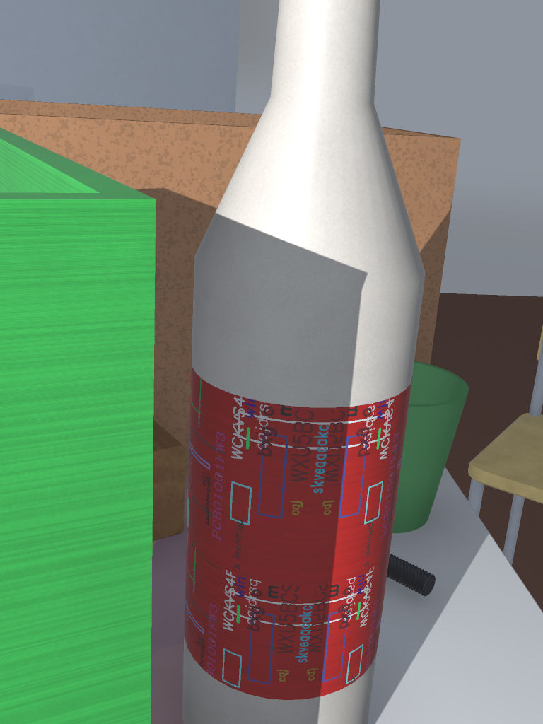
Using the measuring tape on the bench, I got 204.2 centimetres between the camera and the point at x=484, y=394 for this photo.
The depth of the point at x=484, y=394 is 204.2 centimetres.
